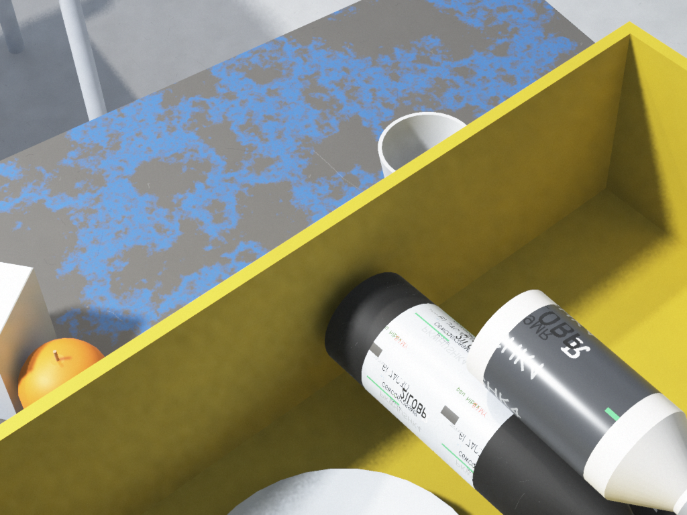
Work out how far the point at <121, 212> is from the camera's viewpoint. 113.4 cm
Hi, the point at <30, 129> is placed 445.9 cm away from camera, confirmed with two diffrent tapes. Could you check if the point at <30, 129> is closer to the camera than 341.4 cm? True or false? False
